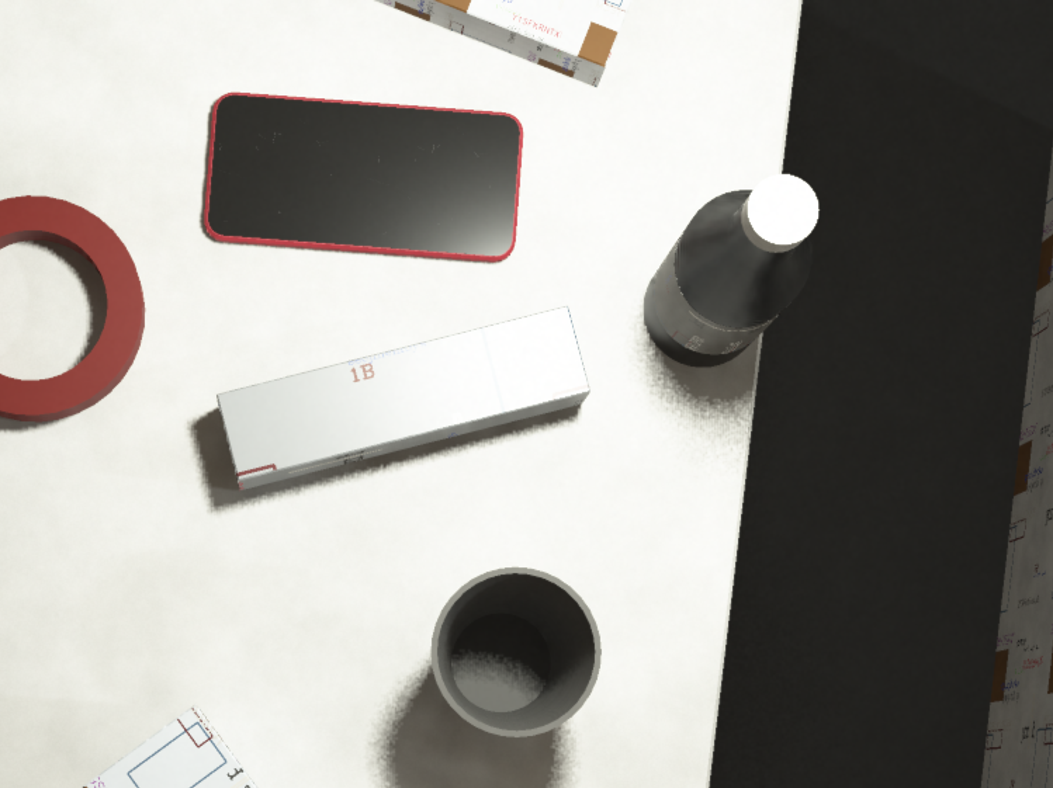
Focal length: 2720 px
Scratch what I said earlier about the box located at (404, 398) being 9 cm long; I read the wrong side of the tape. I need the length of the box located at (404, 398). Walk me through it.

Depth ≈ 133.8 cm
Edge pixels: (228, 442), (580, 353)
Apparent span = √((580 - 228)² + (442 - 353)²) = 363 px
Actual span = depth × apparent span / focal length = 133.8 × 363 / 2720 = 17.9 cm
